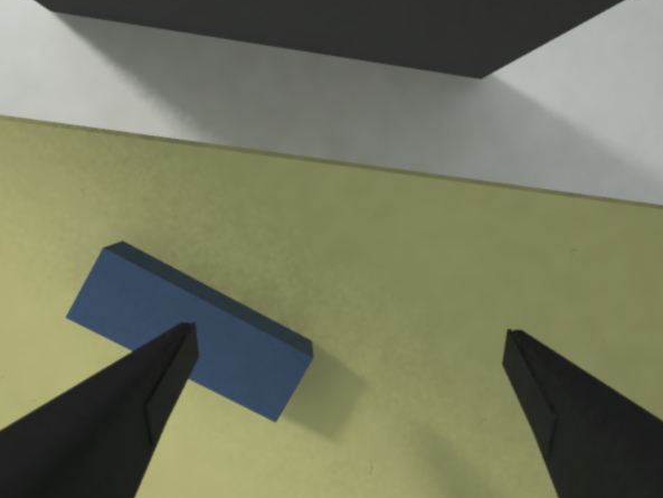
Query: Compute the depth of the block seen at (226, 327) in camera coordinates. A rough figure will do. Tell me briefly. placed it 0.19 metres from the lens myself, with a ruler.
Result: From what you told me, 0.19 metres.
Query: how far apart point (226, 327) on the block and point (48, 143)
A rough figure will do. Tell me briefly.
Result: 0.1 metres
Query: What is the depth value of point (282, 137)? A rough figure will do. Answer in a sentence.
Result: The depth is 0.96 metres.
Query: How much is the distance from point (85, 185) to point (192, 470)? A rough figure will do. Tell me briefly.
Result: 0.13 metres
